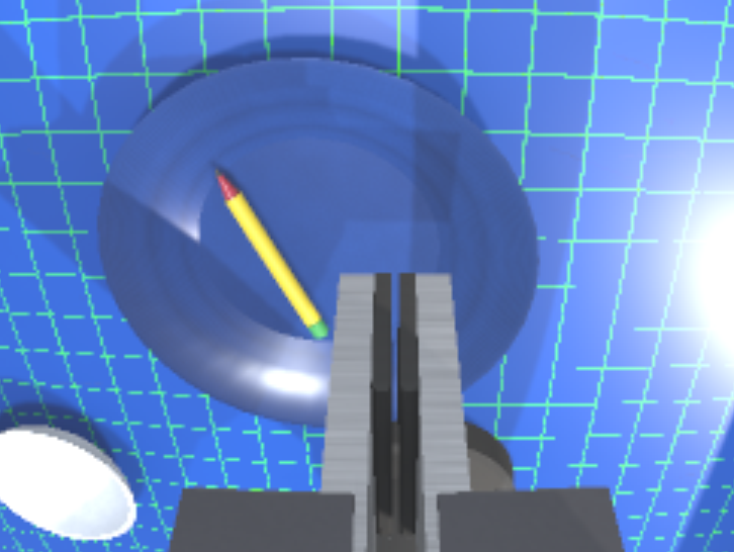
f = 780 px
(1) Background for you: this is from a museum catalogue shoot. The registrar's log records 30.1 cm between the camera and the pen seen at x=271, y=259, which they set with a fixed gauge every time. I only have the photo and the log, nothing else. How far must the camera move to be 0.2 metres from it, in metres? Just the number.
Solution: 0.101
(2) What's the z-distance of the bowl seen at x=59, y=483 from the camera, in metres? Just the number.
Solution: 0.415
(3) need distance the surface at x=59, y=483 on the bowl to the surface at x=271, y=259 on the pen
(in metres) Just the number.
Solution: 0.22
